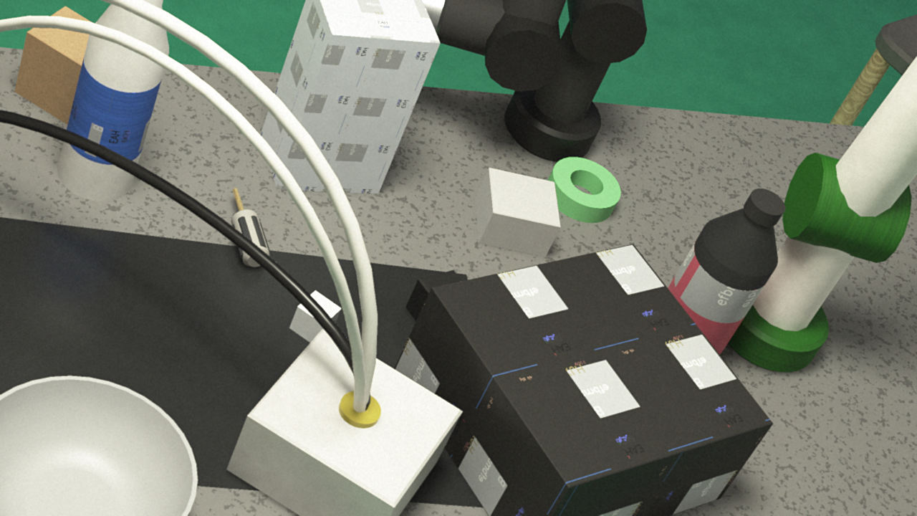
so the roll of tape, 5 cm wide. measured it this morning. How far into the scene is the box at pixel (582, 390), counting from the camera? 100 cm from the camera.
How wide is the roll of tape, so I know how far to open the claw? 5 cm wide.
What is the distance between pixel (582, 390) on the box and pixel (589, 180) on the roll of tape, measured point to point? I get 29 cm.
